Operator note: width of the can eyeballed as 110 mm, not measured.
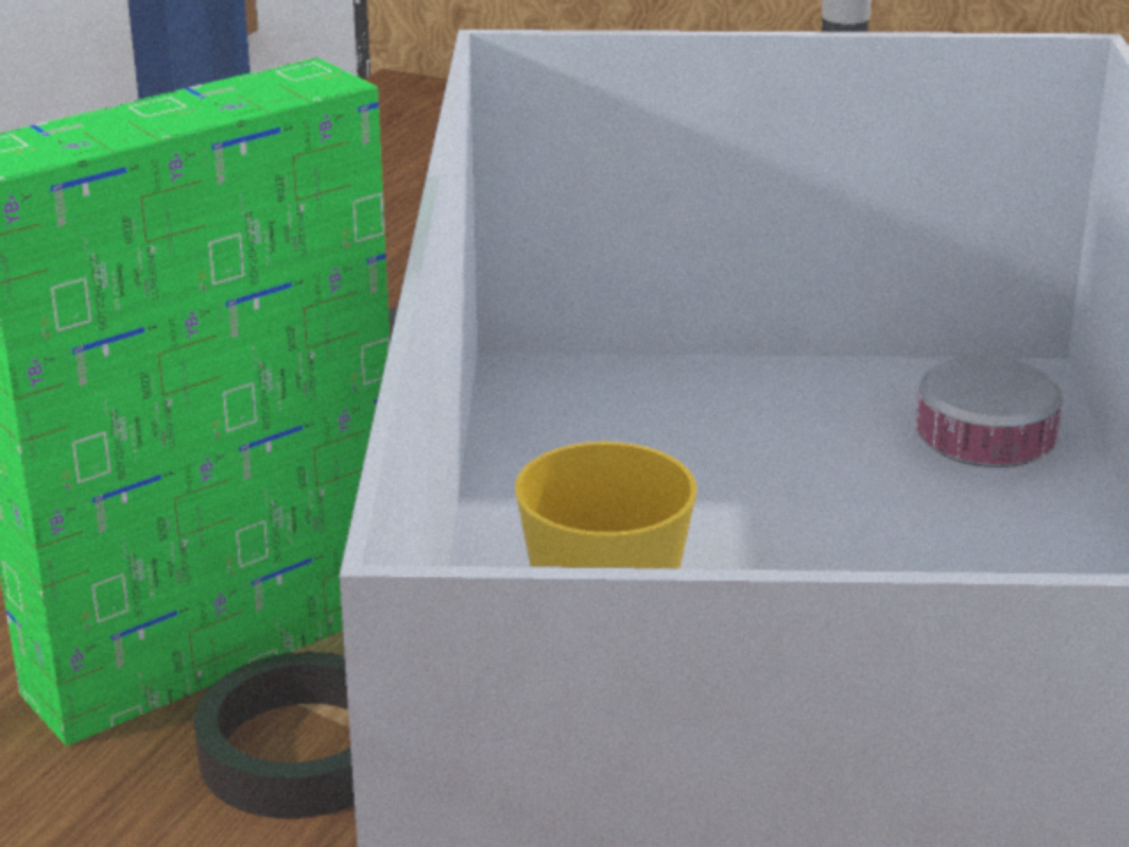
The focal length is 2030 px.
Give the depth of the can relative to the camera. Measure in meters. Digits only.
1.19
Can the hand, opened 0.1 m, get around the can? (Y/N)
Y.
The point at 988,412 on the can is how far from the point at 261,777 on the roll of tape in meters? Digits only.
0.5
